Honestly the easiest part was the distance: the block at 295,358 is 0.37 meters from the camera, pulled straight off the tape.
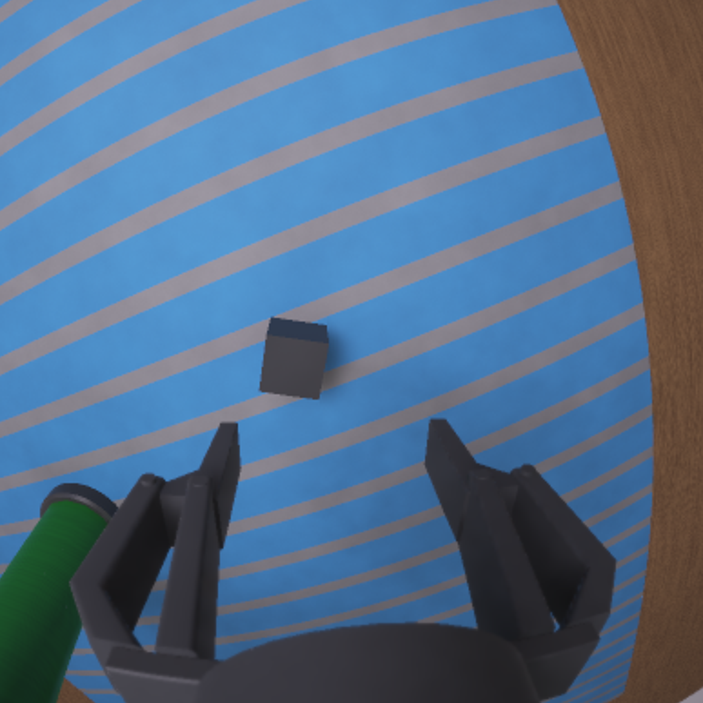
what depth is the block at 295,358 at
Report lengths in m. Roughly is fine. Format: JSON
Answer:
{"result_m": 0.37}
